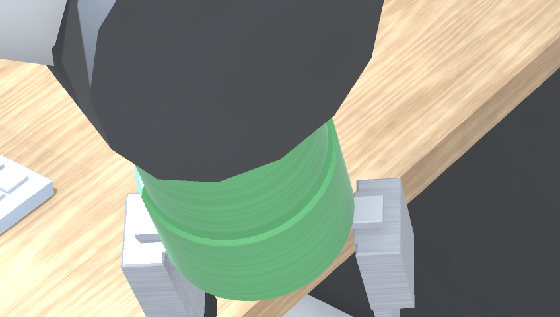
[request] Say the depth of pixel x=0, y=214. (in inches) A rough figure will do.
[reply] 45 inches
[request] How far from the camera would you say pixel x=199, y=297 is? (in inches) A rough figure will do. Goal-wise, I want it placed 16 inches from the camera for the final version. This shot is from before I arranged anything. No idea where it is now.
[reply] 34 inches
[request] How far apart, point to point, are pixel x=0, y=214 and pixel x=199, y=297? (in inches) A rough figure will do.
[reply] 11 inches
